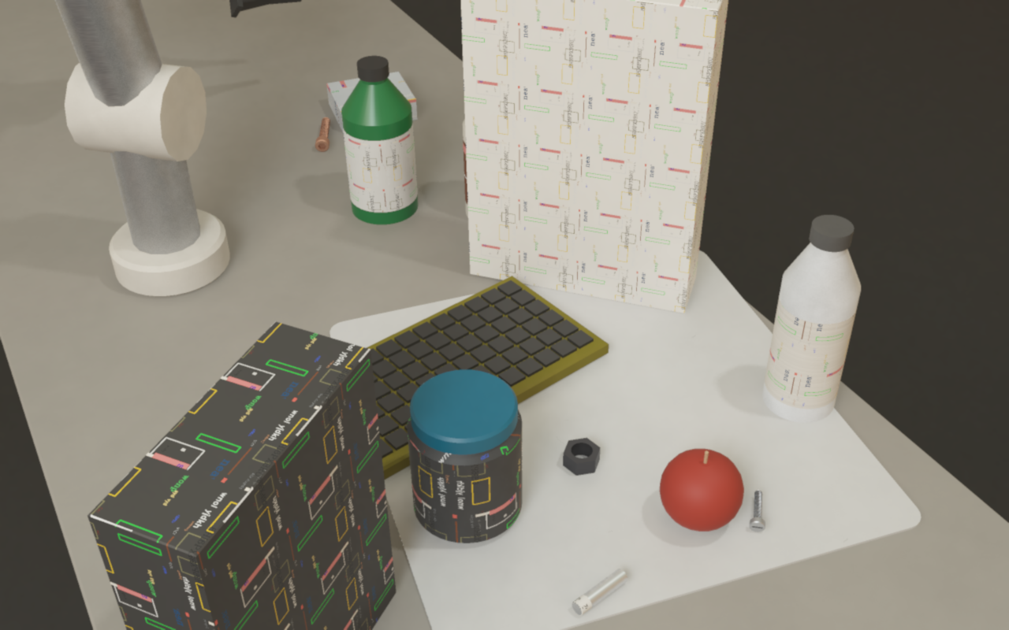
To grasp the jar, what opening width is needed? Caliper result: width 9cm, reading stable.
9cm
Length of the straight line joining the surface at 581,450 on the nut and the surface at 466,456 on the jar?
17.2cm
